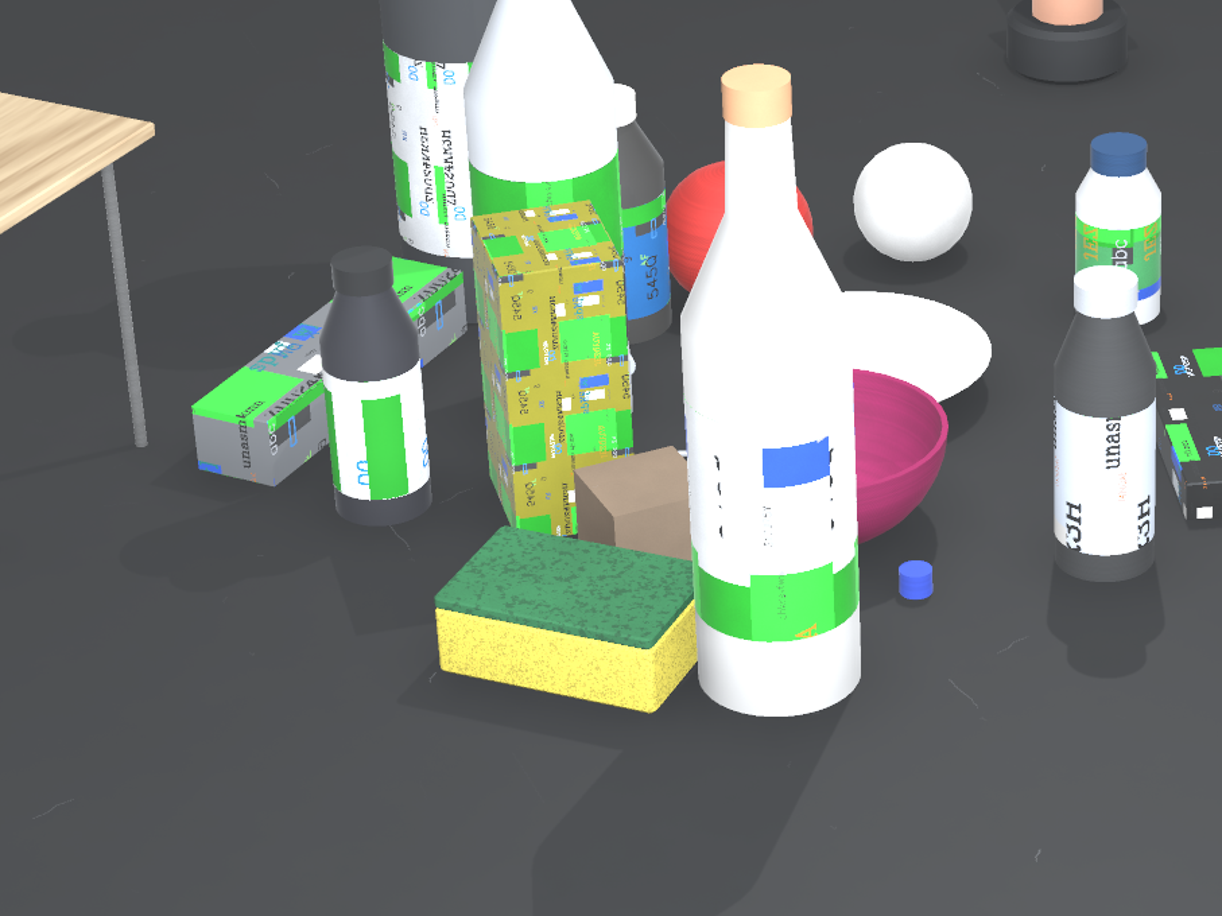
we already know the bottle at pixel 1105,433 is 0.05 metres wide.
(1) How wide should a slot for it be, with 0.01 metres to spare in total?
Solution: 0.06 metres
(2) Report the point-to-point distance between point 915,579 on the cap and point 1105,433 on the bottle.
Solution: 0.12 metres
